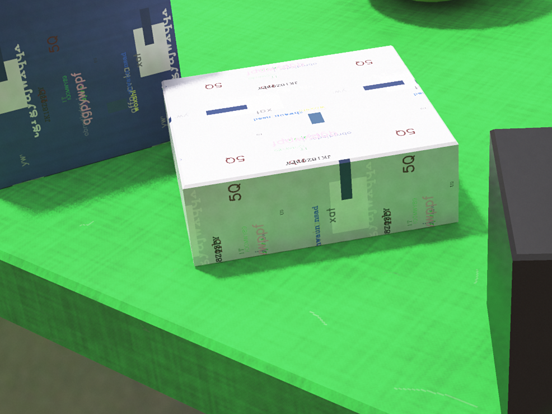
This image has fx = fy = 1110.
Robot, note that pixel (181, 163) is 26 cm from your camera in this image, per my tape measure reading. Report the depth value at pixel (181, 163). 26 cm
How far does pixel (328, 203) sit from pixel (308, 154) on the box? 1.2 cm
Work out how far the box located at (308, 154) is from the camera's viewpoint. 25.8 cm
